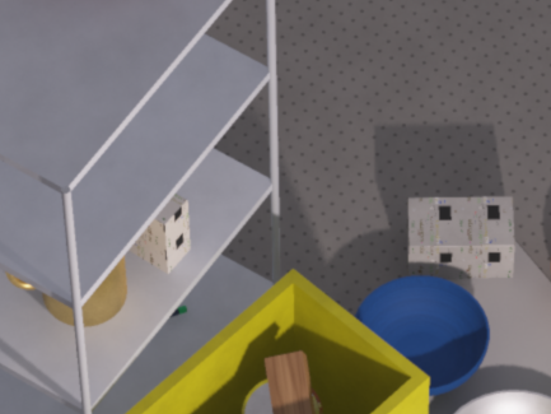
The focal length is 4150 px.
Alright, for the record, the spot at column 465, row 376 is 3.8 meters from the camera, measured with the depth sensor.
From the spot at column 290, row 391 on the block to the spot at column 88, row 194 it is 0.27 meters.
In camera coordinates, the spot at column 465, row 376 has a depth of 3.8 meters.
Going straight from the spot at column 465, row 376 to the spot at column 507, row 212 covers 0.18 meters.
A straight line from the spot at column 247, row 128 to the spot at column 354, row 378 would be 0.39 meters long.
